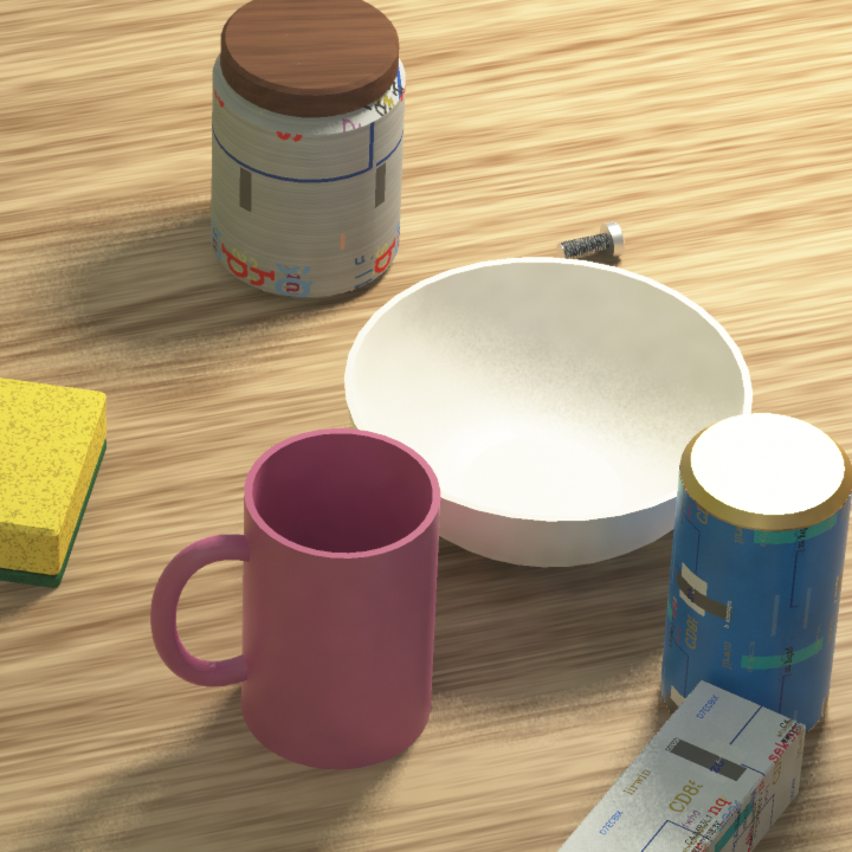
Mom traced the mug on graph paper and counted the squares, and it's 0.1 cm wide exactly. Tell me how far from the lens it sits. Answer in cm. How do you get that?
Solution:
0.1 cm can't be right, so I'll go by the picture.
True span ≈ 10.6 cm
Endpoints: (154, 590), (435, 603)
Span in the image = √((435 − 154)² + (603 − 590)²) = 281 px
Focal length ≈ 5200 px
Distance from the camera = focal length × true span ÷ span in the image = 5200 × 10.6 ÷ 281 = 196.2 cm
